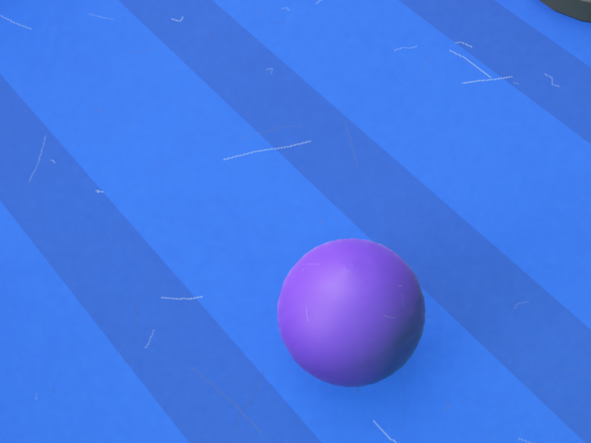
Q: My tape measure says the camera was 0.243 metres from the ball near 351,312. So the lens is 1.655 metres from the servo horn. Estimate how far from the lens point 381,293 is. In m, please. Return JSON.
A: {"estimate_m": 0.245}
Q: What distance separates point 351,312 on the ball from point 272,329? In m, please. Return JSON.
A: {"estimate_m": 0.042}
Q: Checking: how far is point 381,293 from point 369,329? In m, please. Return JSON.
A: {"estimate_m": 0.009}
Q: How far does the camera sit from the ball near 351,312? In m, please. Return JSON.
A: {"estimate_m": 0.243}
